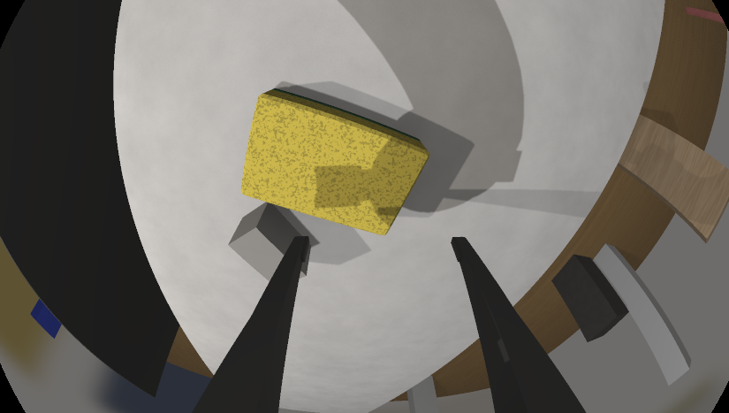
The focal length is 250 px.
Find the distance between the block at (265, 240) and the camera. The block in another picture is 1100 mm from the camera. about 163 mm
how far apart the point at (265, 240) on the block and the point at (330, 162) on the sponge about 72 mm
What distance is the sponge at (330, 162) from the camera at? about 143 mm
